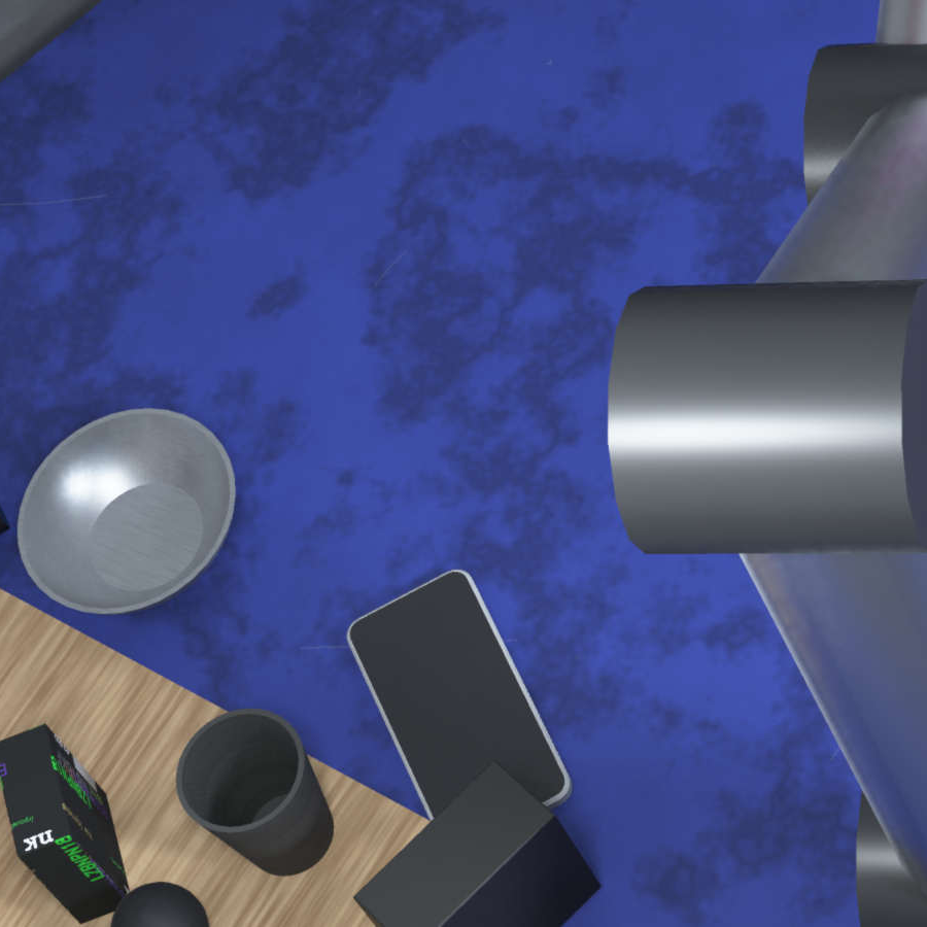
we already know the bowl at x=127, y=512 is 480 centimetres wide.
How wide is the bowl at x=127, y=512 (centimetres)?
That 480 centimetres doesn't fit this picture. I'd estimate 12 centimetres.

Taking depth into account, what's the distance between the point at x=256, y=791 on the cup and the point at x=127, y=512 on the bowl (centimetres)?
20 centimetres.

